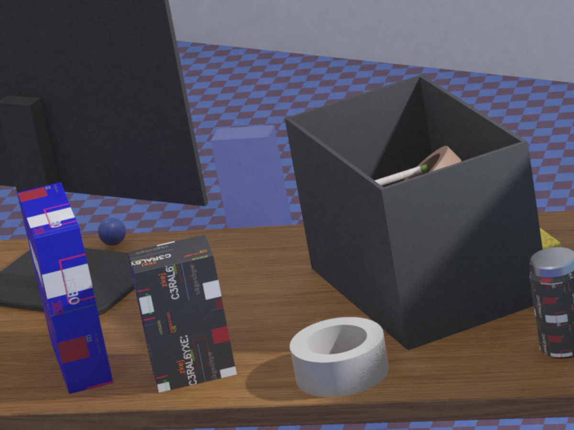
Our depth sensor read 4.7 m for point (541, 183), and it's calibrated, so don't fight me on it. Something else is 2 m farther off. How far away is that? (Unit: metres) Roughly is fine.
6.7 m
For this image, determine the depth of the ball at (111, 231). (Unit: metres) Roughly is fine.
~3 m
